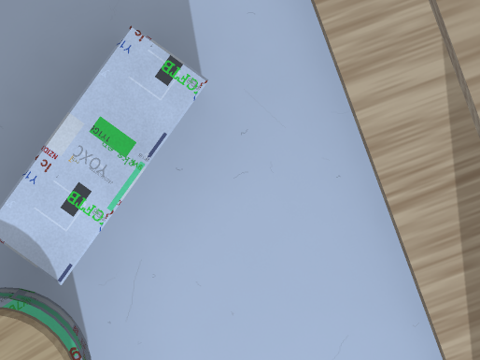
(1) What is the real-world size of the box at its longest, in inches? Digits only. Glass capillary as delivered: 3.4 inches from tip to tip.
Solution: 3.4
